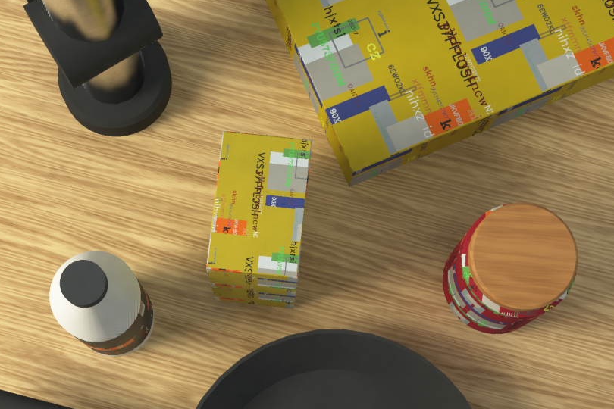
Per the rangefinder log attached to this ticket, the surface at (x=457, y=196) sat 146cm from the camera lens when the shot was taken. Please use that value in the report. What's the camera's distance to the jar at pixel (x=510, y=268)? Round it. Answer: 126cm
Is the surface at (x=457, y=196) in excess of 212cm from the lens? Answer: no
